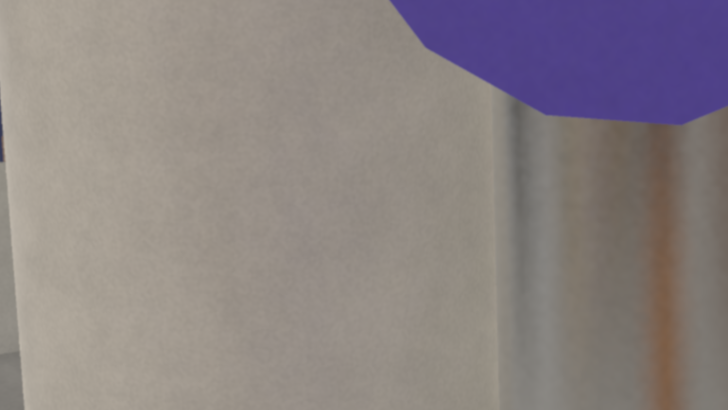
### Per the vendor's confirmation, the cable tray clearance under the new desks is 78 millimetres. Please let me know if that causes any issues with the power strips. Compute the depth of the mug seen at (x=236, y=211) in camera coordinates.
439 millimetres

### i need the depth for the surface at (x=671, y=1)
285 millimetres

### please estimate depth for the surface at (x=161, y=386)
450 millimetres

